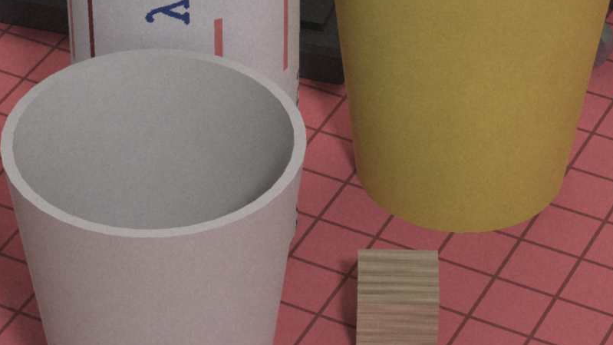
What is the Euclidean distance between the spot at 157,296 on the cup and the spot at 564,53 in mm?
155 millimetres
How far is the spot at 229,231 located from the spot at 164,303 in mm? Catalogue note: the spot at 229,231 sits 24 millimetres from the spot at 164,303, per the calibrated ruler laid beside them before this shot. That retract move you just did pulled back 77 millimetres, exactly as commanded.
24 millimetres
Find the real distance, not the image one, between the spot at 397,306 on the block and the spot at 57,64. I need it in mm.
160 millimetres
